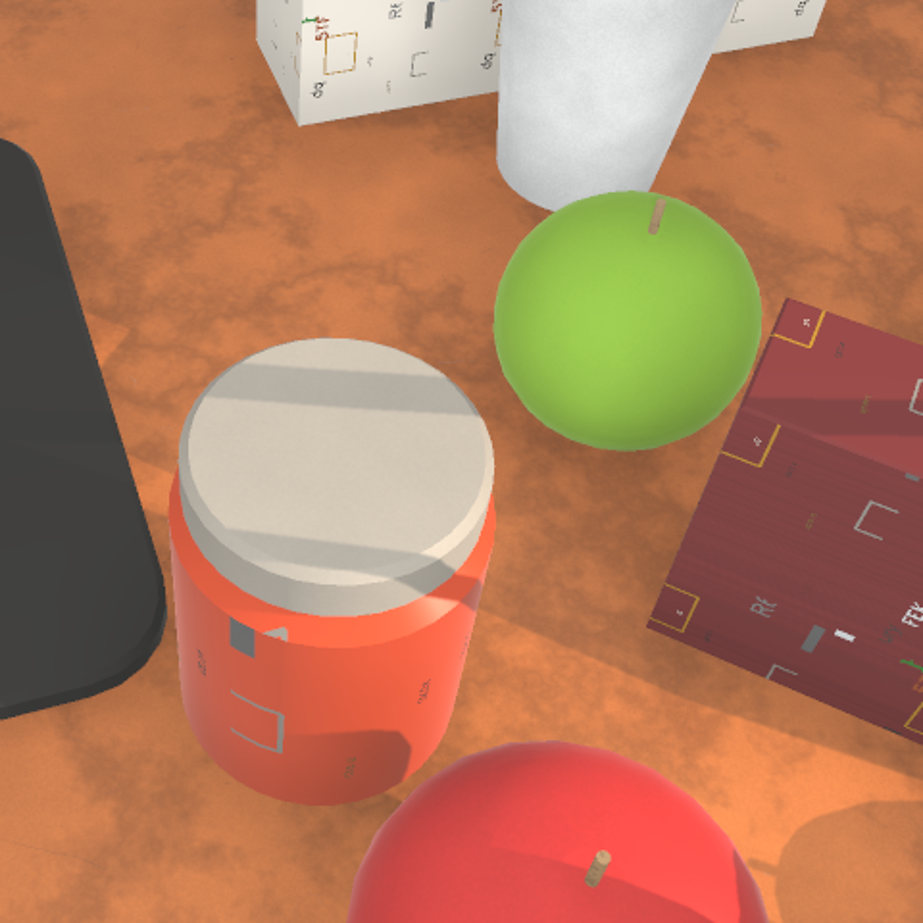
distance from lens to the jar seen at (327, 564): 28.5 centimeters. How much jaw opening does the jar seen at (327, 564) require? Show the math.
Distance from the camera = 28.5 cm (given)
Edge pixels: (174, 572), (485, 572)
Apparent size = 485 - 174 = 311 px
Focal length ≈ 1390 px
True size = distance from the camera * apparent size / focal length = 28.5 * 311 / 1390 = 6.4 cm
